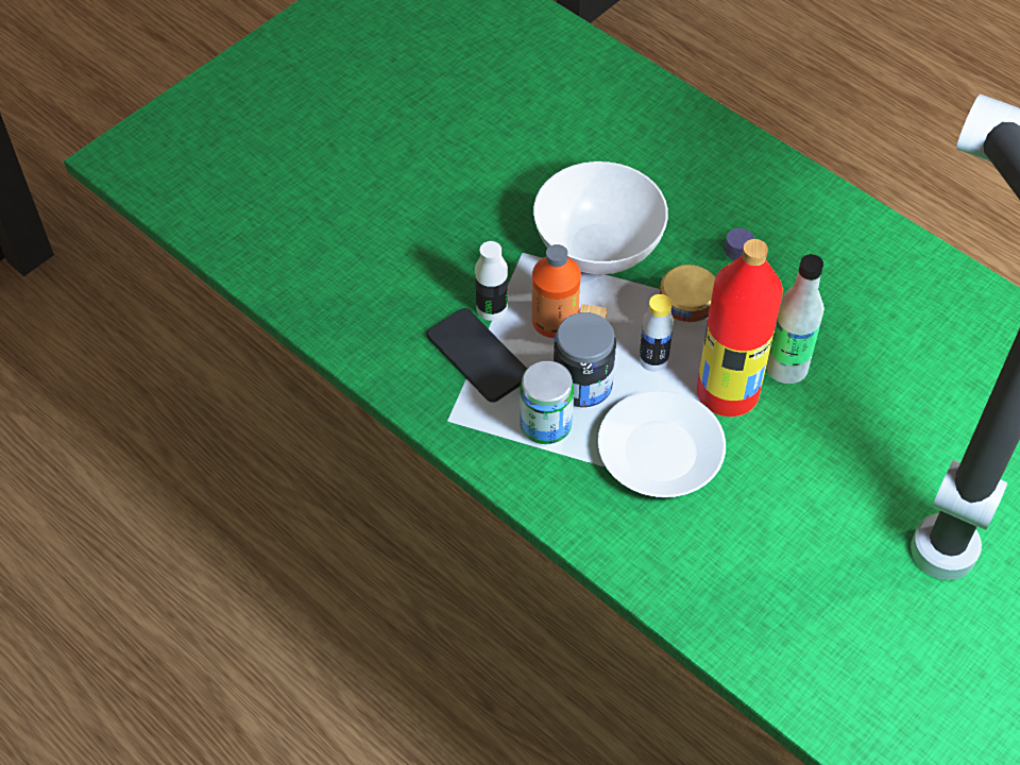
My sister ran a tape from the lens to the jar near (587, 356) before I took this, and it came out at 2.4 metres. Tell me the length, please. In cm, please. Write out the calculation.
Distance ~ 240.0 cm (your figure)
Edge pixels: (584, 312), (584, 406)
Apparent size = 406 - 312 = 94 px
Focal length ~ 1570 px
Actual size = distance * apparent size / focal length = 240.0 * 94 / 1570 = 14.4 cm
